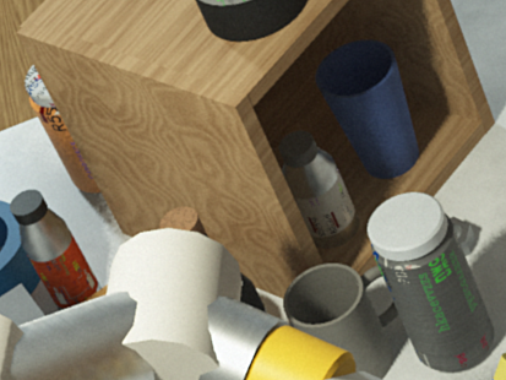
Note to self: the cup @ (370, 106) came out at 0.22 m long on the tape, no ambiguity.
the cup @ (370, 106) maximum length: 0.22 m
